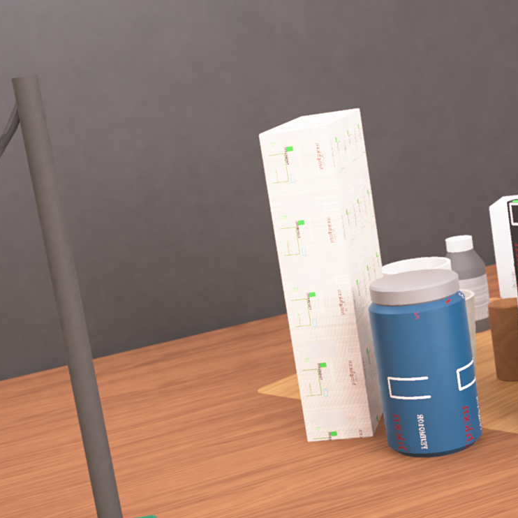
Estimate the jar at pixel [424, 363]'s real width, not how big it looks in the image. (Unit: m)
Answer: 0.08 meters
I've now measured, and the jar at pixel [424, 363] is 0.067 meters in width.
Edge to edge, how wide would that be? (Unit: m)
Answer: 0.067 meters
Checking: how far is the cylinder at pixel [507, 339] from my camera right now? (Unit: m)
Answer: 0.979 meters
